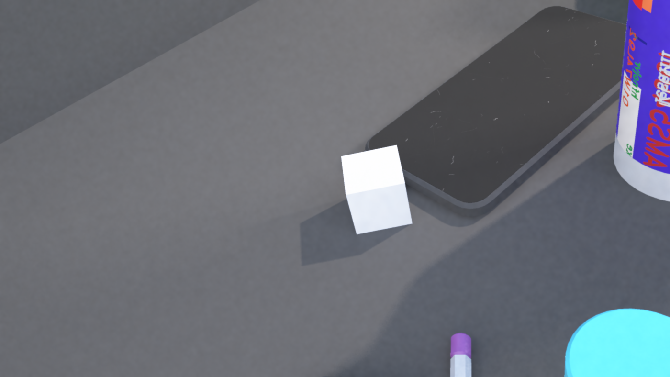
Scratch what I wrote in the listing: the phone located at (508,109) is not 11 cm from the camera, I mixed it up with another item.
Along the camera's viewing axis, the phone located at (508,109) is 32 cm out.
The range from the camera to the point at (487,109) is 33 cm.
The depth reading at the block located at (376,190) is 28 cm.
